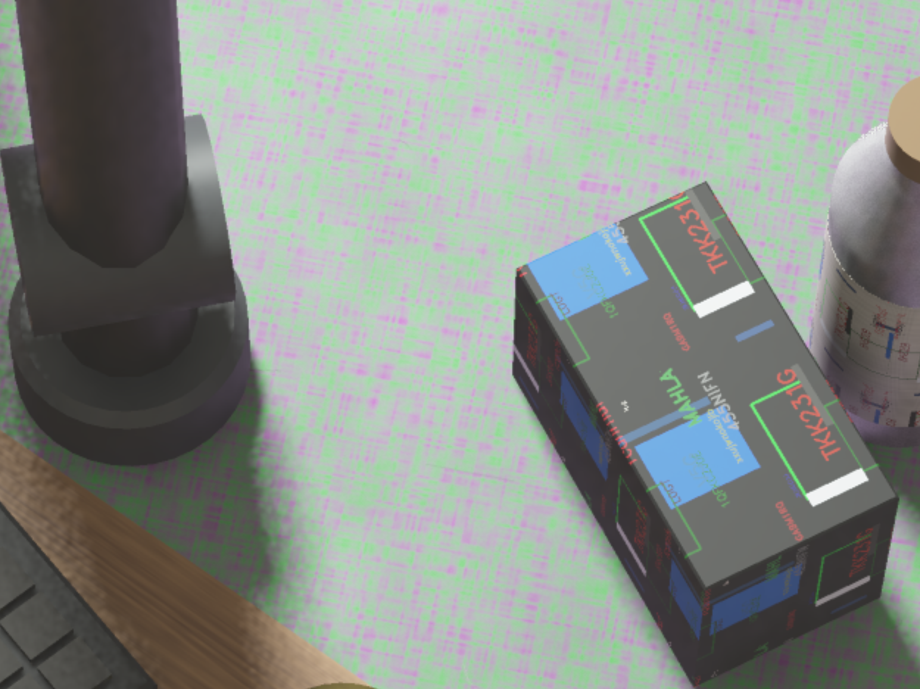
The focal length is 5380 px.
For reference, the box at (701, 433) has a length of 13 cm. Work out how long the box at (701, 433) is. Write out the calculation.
True size ≈ 13.0 cm (as stated)
There's nothing to calculate: the length is 13.0 cm.
